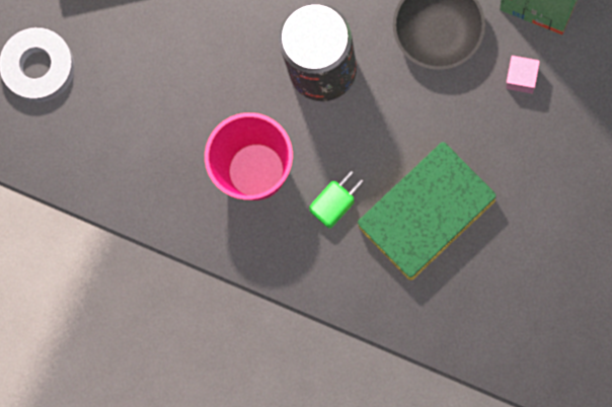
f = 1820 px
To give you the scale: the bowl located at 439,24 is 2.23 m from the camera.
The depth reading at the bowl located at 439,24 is 2.23 m.
